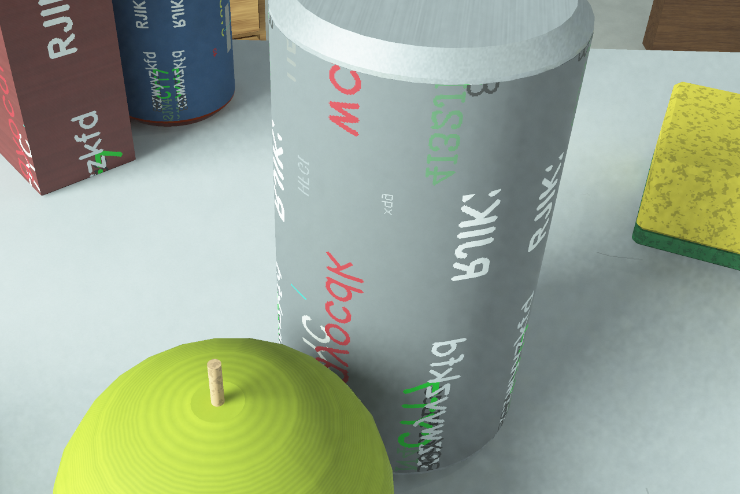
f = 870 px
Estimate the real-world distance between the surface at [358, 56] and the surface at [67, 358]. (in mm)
149 millimeters

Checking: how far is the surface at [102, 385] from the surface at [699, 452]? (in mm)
168 millimeters

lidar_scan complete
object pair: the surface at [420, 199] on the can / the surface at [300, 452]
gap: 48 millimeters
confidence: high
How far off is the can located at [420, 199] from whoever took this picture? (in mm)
154 millimeters

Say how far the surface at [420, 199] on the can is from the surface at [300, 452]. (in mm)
48 millimeters

